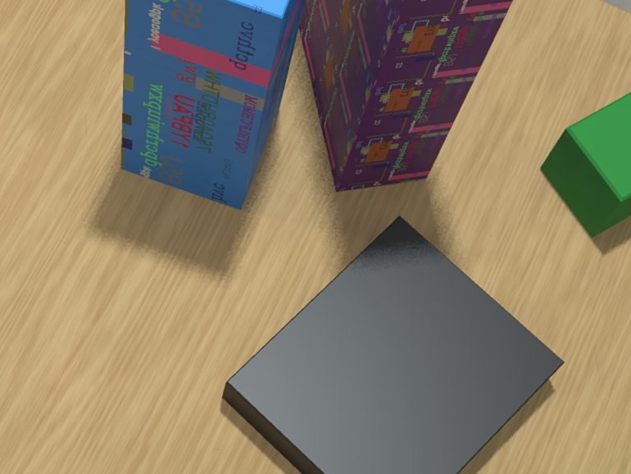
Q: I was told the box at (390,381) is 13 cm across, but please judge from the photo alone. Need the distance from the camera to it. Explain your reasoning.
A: True span: about 14.2 cm
Endpoints: (300, 471), (478, 285)
Apparent span = sqrt((478 - 300)^2 + (471 - 285)^2) = 257 px
Focal length: about 1420 px
Depth = focal length * true span / apparent span = 1420 * 14.2 / 257 = 78.5 cm
